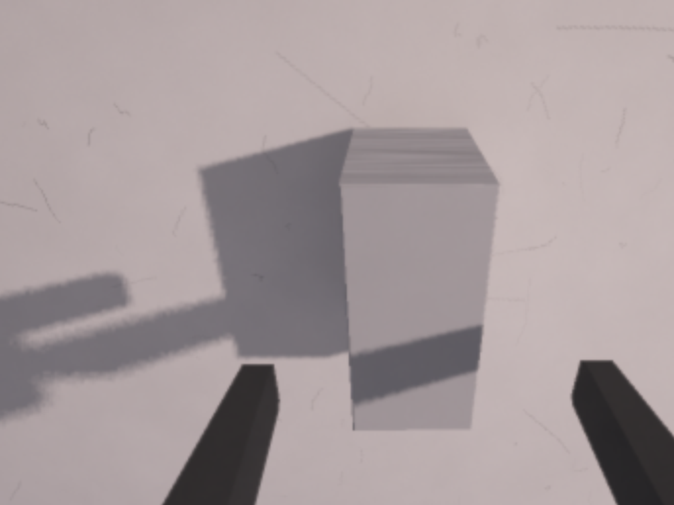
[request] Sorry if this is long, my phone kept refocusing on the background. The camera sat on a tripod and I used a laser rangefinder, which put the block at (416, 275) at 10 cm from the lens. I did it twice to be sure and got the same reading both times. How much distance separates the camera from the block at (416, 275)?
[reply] 10 cm
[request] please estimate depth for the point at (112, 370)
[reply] 18.6 cm
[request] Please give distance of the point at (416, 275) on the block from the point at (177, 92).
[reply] 8.3 cm
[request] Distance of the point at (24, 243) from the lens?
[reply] 16.3 cm
